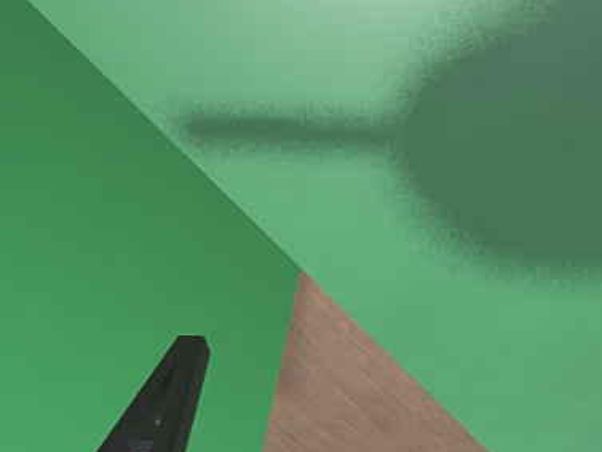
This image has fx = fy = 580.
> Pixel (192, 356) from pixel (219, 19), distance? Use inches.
3.6 inches
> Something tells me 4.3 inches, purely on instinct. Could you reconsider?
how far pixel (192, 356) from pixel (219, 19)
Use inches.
3.6 inches
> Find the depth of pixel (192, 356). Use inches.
4.7 inches
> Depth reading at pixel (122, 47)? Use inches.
6.8 inches
